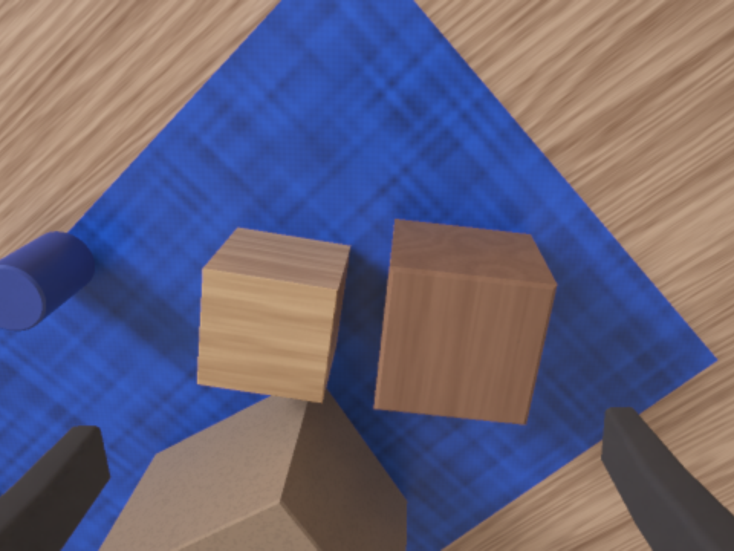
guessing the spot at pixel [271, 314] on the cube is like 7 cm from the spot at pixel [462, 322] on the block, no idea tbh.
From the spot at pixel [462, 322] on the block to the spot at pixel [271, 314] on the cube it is 6.3 cm.
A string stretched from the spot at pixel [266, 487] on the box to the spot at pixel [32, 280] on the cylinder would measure 10.5 cm.
